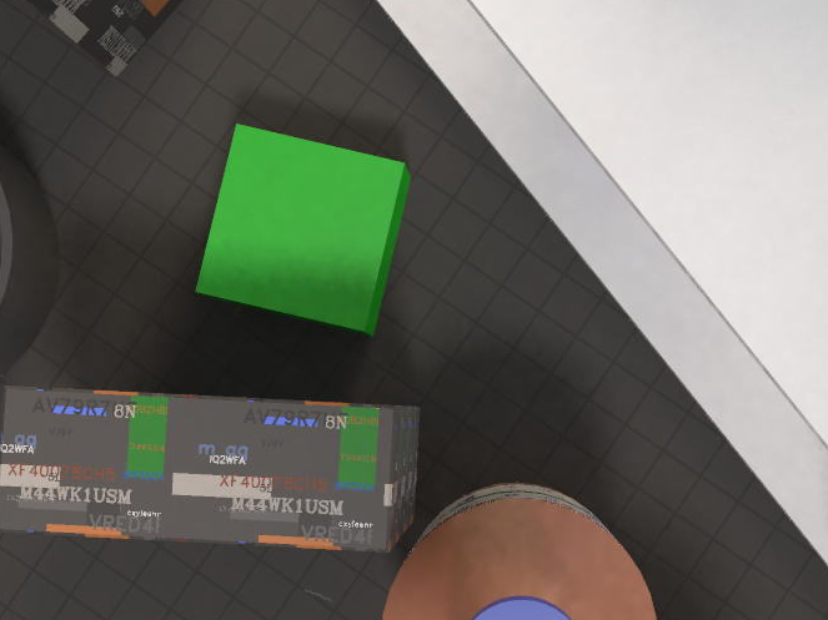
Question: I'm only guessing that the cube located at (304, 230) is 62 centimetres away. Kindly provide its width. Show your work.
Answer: Depth ≈ 74.3 cm
Edges: (216, 209), (392, 250)
Size in pixels = √((392 - 216)² + (250 - 209)²) = 181 px
Focal length ≈ 2520 px
Physical size = depth · size in pixels / focal length = 74.3 · 181 / 2520 = 5.3 cm
